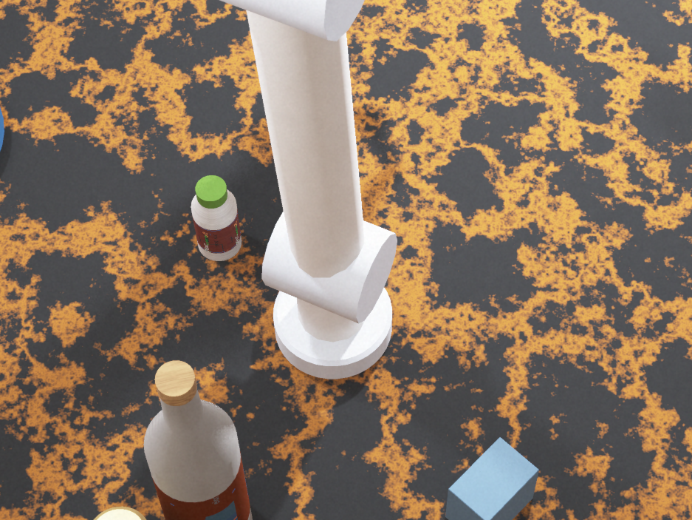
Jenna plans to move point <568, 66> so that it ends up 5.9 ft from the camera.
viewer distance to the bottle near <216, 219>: 5 ft.
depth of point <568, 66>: 5.5 ft.
